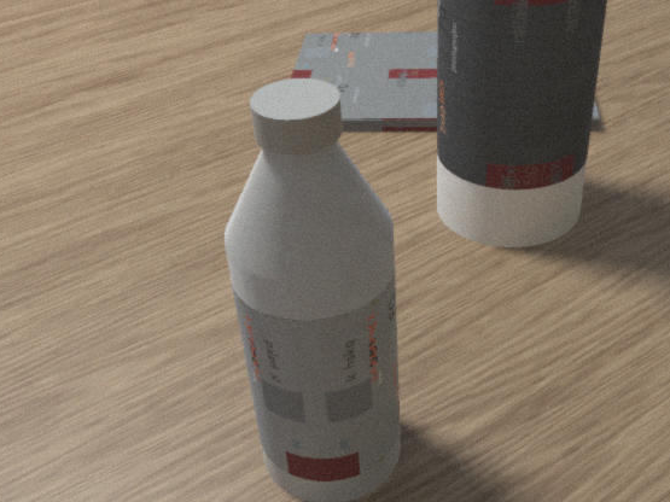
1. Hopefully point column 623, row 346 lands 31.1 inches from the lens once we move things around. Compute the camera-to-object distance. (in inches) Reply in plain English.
The distance between the lens and point column 623, row 346 is 16.7 inches.
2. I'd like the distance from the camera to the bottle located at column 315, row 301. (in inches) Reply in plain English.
The distance between the lens and the bottle located at column 315, row 301 is 11.5 inches.
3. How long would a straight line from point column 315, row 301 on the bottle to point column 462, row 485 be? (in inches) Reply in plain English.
The vector from point column 315, row 301 on the bottle to point column 462, row 485 has a length of 4.9 inches.
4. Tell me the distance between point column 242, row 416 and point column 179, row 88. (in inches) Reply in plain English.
Straight-line distance, point column 242, row 416 to point column 179, row 88: 14.6 inches.
